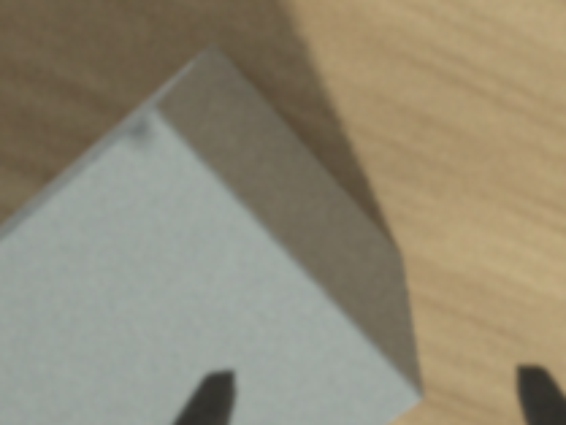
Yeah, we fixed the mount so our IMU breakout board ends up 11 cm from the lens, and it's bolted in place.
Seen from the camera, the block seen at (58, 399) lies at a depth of 12.1 cm.
